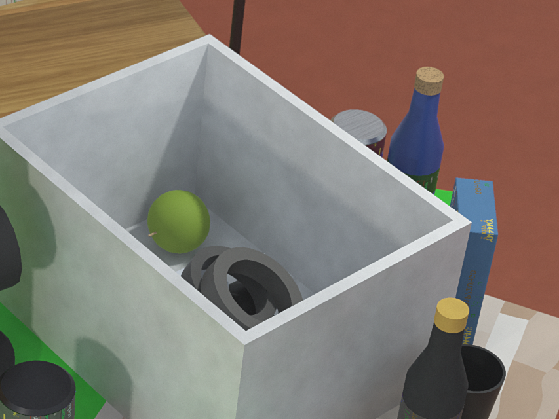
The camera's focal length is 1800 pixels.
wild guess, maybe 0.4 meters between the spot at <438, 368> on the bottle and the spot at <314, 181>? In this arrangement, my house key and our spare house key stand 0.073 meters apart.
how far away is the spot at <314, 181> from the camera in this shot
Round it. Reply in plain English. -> Close to 1.9 meters.
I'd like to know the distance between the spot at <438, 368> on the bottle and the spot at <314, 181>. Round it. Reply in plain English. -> I get 0.3 meters.
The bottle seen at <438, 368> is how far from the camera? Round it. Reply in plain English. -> The depth is 1.7 meters.
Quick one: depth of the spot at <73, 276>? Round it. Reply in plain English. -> 1.8 meters, roughly.
